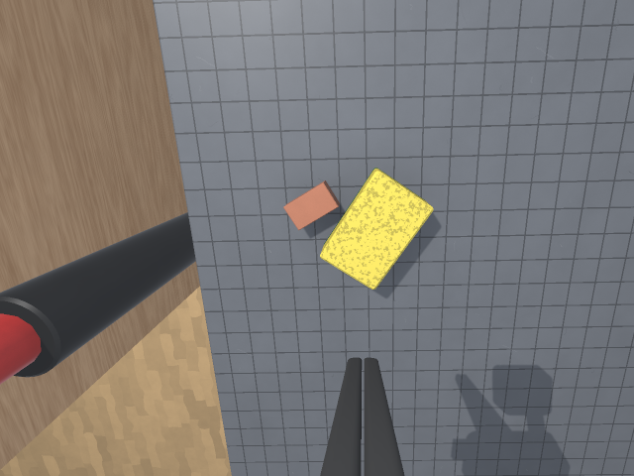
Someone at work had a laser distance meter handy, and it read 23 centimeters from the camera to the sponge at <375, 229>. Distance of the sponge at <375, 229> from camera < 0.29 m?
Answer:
Yes.
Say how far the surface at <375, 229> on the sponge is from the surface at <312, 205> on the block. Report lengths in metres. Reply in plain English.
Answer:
Straight line: 0.049 m.
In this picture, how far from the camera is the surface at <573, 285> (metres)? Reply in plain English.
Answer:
That's 0.251 m.
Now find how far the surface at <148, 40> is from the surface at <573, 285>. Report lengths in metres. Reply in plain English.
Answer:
Straight line: 0.826 m.
